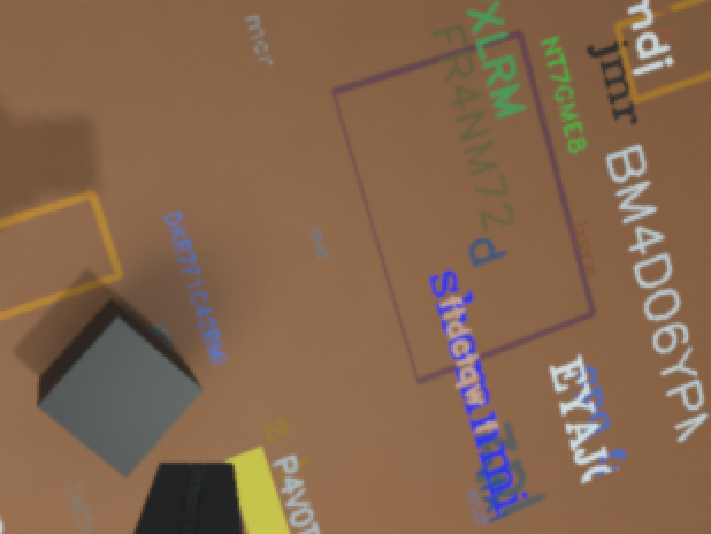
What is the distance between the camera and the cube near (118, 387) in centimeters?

23.4 cm

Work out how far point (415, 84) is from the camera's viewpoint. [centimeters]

28.2 cm

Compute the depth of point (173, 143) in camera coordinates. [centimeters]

26 cm

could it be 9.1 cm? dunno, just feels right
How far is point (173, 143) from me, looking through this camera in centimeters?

26 cm

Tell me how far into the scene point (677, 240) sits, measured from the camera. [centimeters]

31.8 cm

